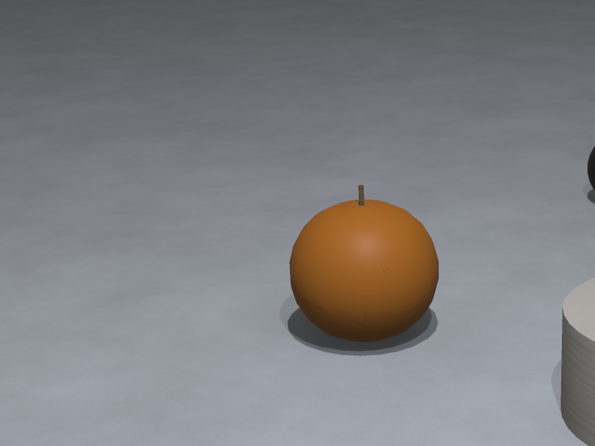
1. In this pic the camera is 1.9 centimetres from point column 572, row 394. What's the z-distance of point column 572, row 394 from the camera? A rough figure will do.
Roughly 55 centimetres. The 1.9 centimetres figure must have the wrong number or unit.
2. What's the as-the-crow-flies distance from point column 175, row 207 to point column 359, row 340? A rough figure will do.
27 centimetres
